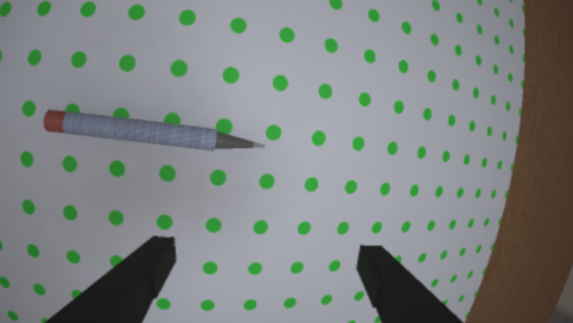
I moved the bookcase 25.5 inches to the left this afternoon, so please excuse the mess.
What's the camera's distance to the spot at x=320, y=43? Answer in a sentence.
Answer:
It's 8.1 inches away.
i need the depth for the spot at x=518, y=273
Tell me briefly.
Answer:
Roughly 78.9 inches from the viewpoint.
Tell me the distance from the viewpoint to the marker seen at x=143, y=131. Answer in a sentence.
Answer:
It's roughly 6.6 inches from the lens.
